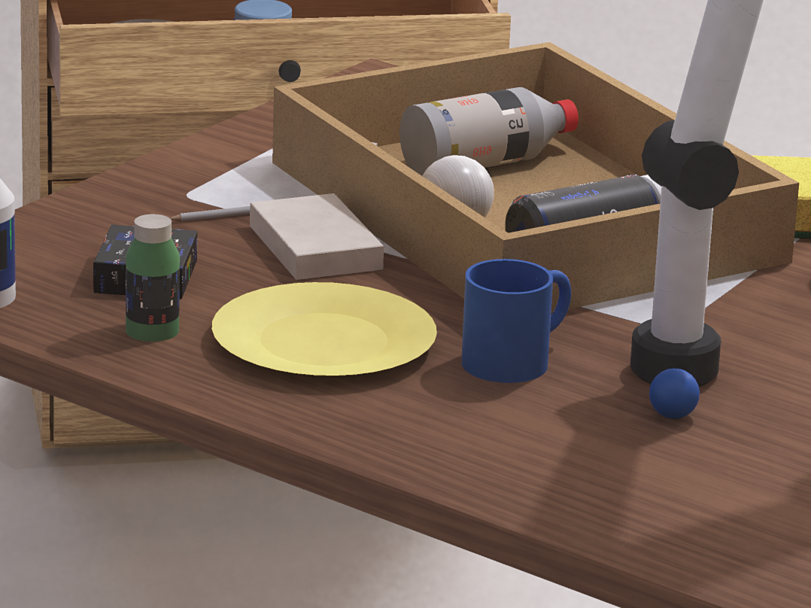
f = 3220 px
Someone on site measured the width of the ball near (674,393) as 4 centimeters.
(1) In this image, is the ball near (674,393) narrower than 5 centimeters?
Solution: Yes
